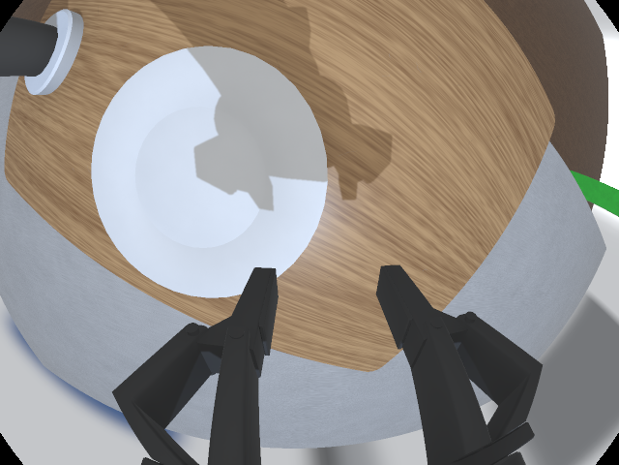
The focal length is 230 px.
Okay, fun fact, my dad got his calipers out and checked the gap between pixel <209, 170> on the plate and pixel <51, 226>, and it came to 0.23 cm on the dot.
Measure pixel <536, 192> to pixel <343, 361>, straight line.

0.333 m

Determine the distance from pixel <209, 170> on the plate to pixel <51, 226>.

About 0.228 m, going by the photo. Is 0.23 cm a typo?

